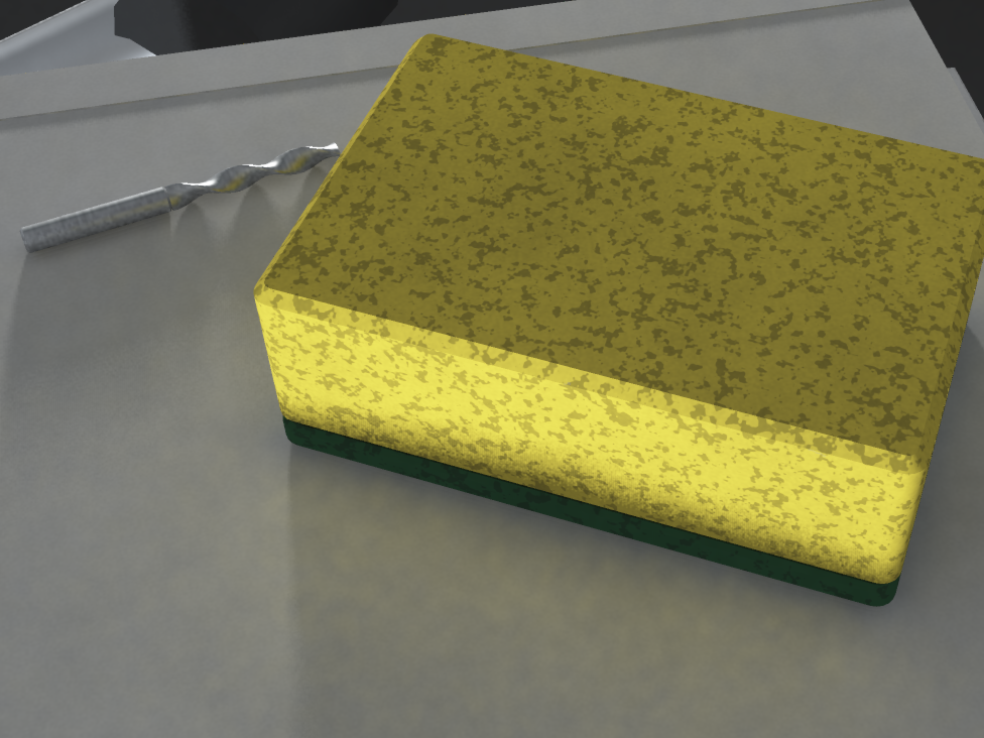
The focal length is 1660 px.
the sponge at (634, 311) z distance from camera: 11 inches
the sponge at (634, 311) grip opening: 4 inches
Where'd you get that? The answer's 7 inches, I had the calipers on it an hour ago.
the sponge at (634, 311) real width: 7 inches
